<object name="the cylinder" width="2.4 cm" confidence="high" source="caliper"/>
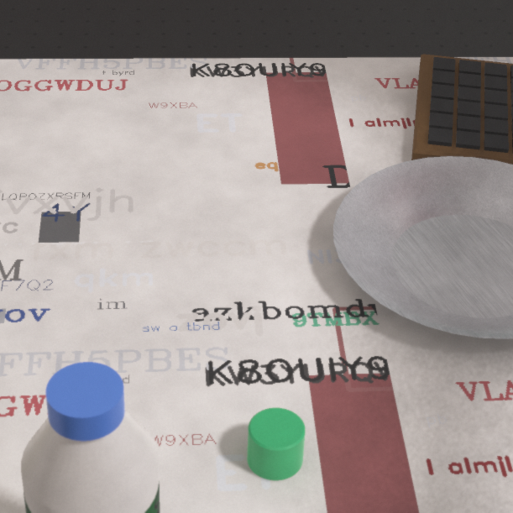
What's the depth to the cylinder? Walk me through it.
Real size = 2.4 cm (given)
Endpoints: (248, 441), (303, 446)
Size in the image = √((303 - 248)² + (446 - 441)²) = 55 px
Focal length ≈ 1250 px
Distance = focal length × real size / size in the image = 1250 × 2.4 / 55 = 54.5 cm
